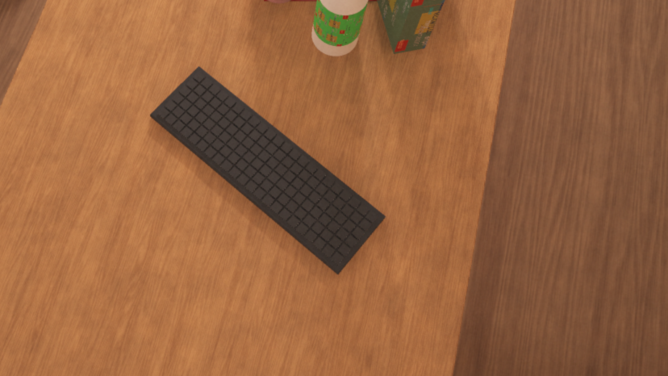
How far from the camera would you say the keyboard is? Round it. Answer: 151 centimetres
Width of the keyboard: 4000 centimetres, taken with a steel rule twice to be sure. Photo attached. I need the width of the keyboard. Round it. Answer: 4000 centimetres can't be right. It looks like about 13 centimetres.
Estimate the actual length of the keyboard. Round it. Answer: 43 centimetres
